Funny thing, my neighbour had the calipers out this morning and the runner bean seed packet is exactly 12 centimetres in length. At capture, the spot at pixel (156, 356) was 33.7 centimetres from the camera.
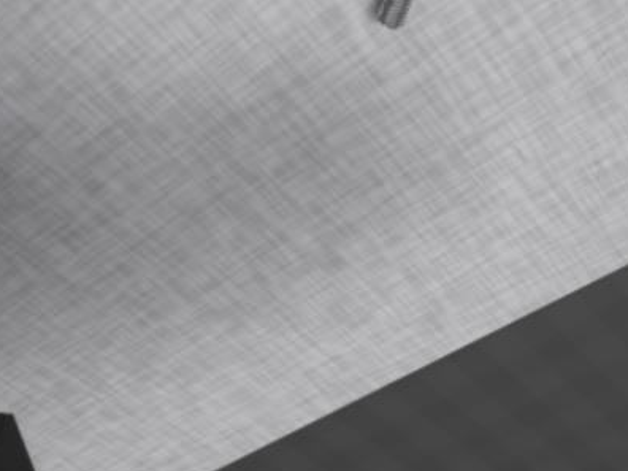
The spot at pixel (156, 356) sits 33.7 centimetres from the camera.
